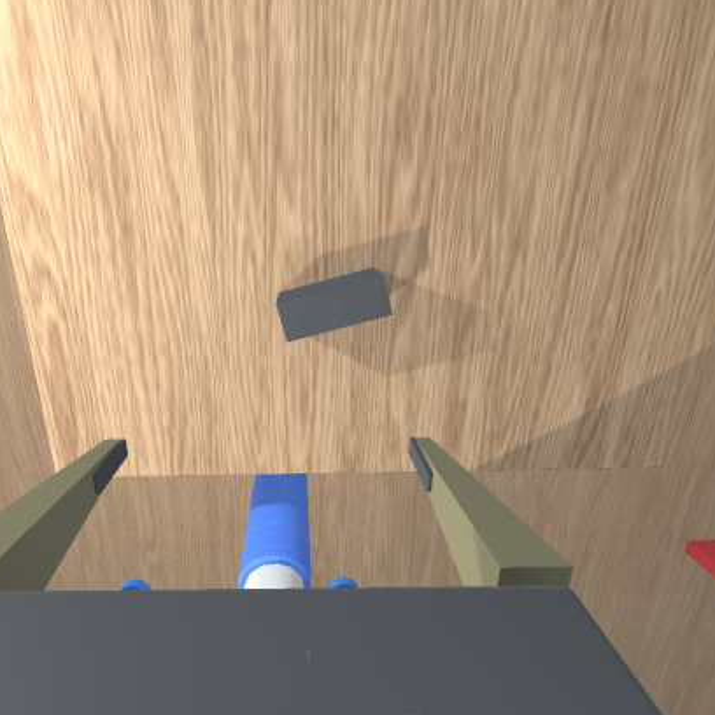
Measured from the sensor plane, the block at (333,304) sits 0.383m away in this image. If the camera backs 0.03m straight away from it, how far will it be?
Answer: It works out to 0.413m.
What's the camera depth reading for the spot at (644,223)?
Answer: 0.469m from the camera.
